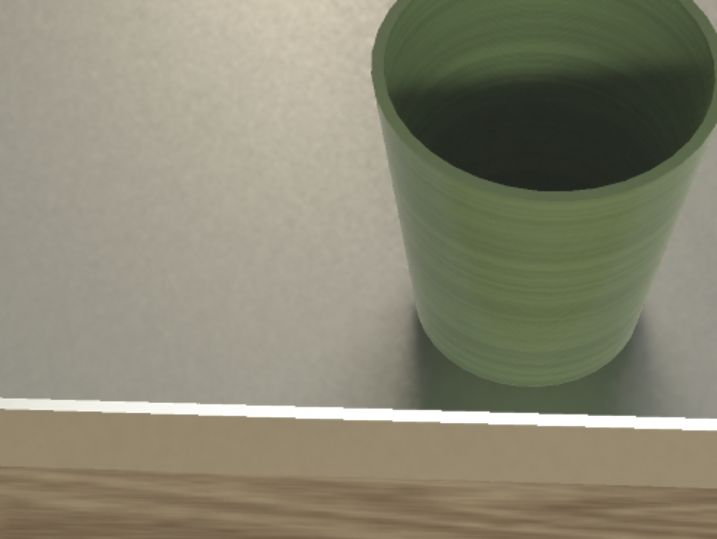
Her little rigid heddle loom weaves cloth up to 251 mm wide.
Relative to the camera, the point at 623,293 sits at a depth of 641 mm.
